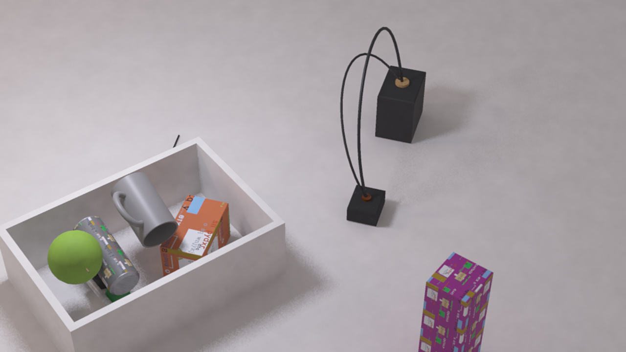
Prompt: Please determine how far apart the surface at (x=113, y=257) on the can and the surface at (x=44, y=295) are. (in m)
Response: Approx. 0.13 m

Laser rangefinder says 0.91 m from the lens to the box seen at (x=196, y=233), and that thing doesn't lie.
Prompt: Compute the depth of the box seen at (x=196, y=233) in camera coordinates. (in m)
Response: 0.91 m

